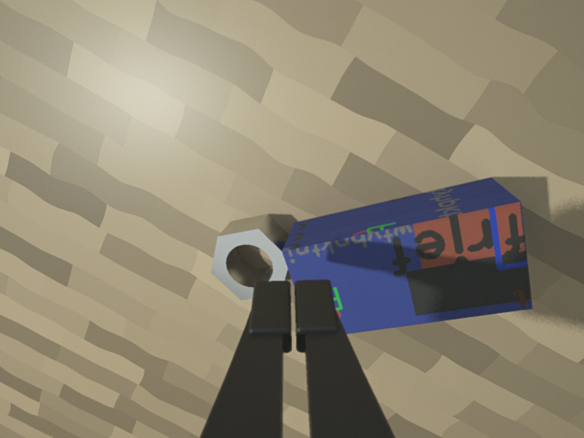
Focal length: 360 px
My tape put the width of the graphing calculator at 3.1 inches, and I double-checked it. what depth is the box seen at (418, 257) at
About 4.9 inches

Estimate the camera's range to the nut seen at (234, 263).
About 6.5 inches

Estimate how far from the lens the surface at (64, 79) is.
About 6.1 inches

